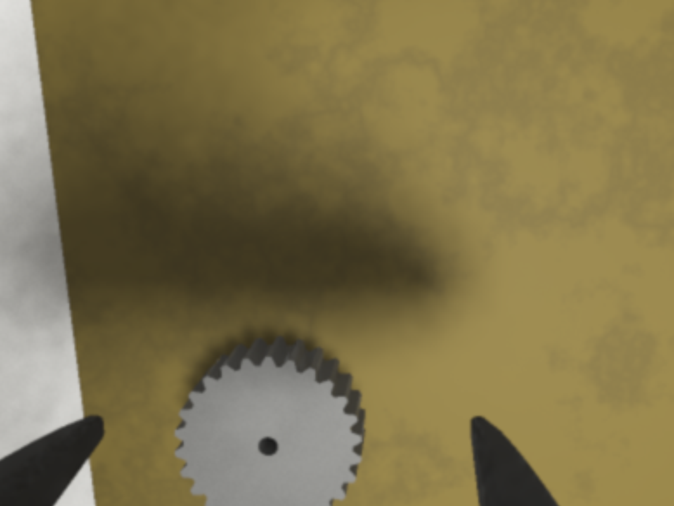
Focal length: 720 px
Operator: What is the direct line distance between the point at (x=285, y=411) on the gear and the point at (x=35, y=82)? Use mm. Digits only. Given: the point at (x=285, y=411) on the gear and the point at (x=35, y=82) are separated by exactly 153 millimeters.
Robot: 153
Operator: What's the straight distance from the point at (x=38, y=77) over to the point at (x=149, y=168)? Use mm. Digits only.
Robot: 52
